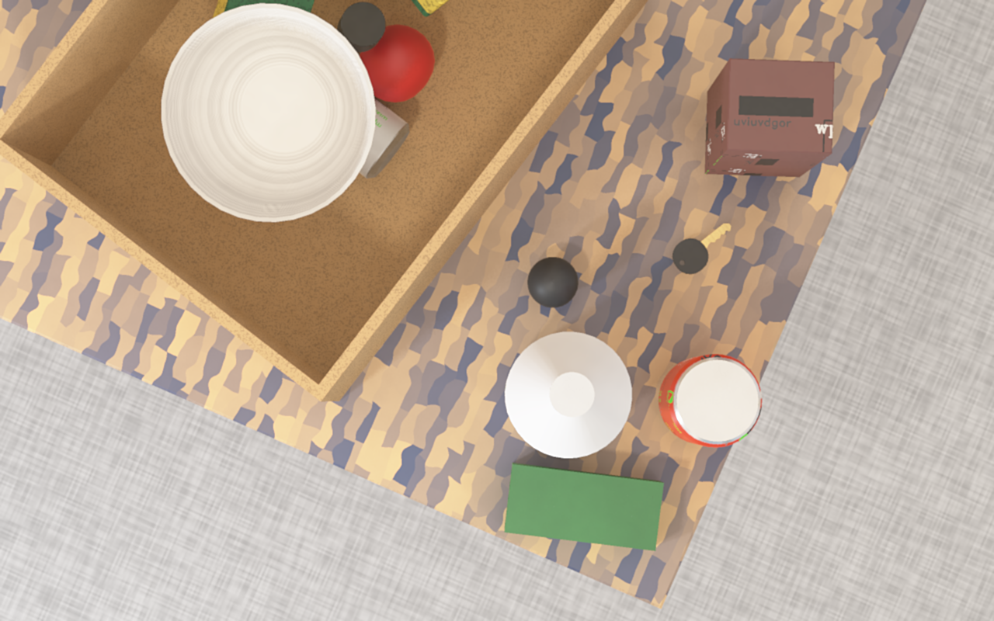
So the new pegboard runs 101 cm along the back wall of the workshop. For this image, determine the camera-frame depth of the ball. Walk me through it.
Real size ~ 3.9 cm
Opposite edges: (527, 282), (578, 282)
Apparent size = 578 - 527 = 51 px
Focal length ~ 2680 px
Depth = focal length * real size / apparent size = 2680 * 3.9 / 51 = 204.9 cm
